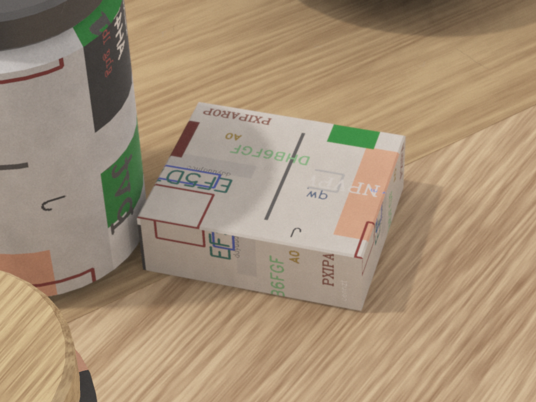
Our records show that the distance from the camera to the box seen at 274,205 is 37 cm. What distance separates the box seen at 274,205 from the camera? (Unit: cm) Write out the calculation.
Distance from the camera = 37.0 cm (as stated)
So the depth is 37.0 cm.
